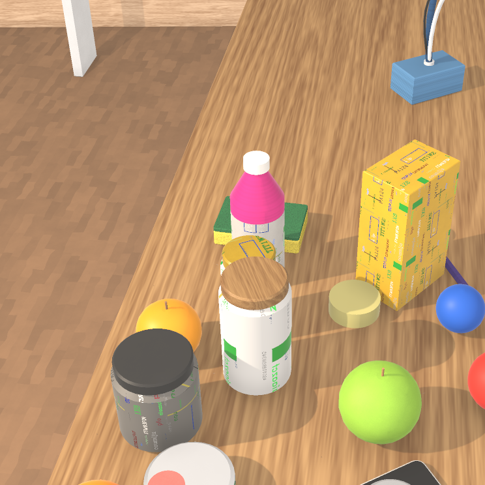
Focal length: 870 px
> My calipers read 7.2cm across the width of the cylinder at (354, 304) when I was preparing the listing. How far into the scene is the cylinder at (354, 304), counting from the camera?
122.9cm.
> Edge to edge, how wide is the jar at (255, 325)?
8.6cm.
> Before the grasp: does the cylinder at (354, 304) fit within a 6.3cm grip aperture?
No.
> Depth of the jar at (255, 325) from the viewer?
104.2cm.
